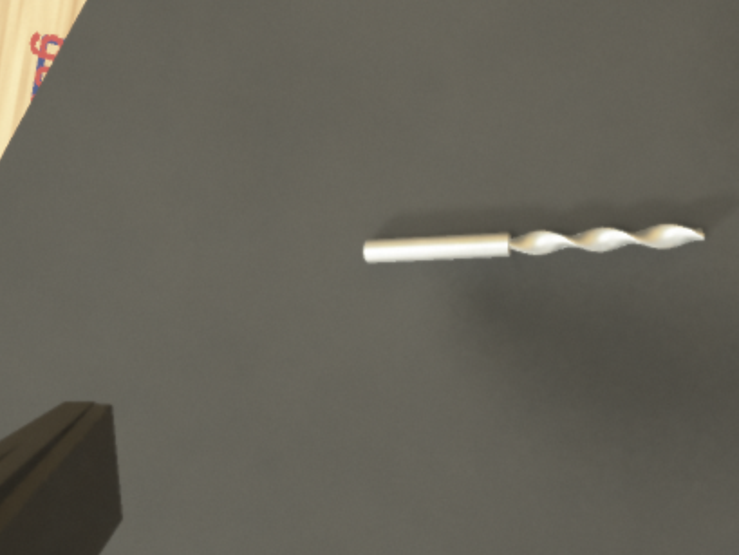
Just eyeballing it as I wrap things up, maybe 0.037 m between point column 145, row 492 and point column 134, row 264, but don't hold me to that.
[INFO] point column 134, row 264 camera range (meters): 0.231
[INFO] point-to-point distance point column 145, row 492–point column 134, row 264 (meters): 0.064
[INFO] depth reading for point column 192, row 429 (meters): 0.236
